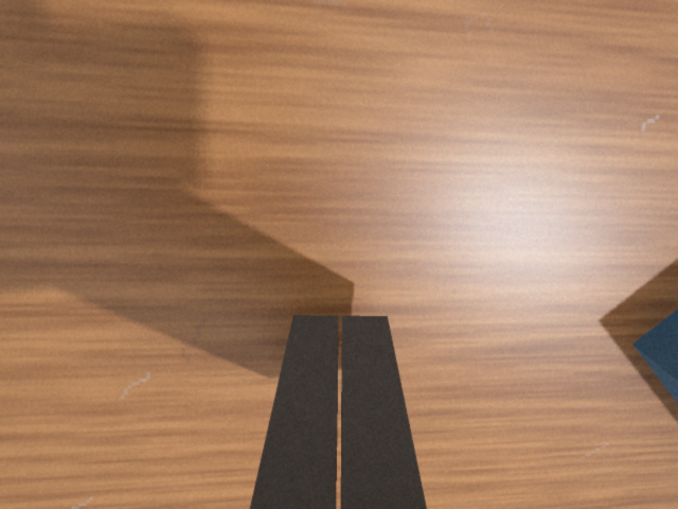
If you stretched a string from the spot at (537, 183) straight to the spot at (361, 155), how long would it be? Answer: about 36 millimeters
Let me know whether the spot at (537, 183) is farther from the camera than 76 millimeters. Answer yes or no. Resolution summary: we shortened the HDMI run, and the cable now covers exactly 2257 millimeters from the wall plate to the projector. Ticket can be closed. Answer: yes
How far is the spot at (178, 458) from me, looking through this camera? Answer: about 120 millimeters
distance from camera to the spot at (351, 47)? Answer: about 93 millimeters
